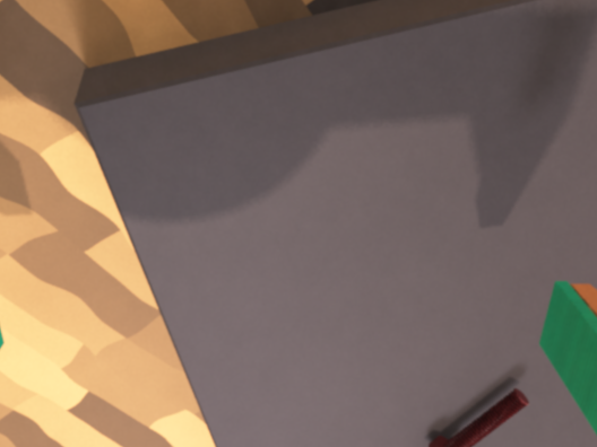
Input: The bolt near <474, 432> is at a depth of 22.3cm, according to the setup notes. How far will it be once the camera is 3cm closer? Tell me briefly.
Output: It works out to 19.3cm.
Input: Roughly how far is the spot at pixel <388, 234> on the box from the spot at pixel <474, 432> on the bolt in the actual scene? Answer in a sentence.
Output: The direct distance between the spot at pixel <388, 234> on the box and the spot at pixel <474, 432> on the bolt works out to 9.7cm.
